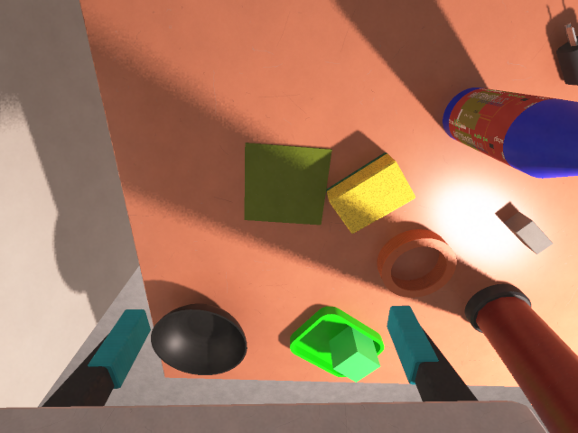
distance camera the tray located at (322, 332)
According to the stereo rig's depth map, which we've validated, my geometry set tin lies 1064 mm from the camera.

500 mm.

